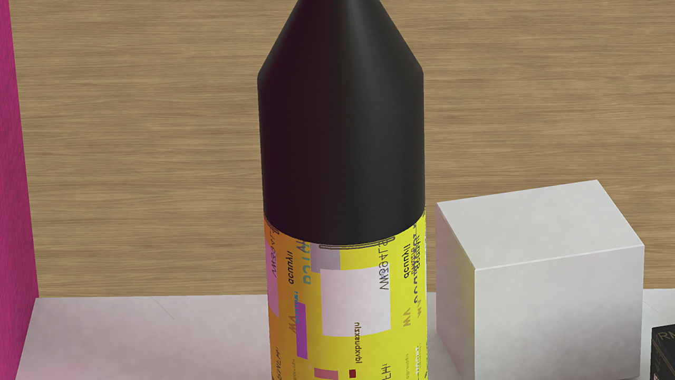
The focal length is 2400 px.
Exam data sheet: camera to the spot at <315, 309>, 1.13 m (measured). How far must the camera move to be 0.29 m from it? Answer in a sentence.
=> That would be 0.84 m.
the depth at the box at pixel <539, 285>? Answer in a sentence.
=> It's 1.21 m away.
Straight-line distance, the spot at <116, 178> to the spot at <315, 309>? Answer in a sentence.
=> It comes to 1.48 m.
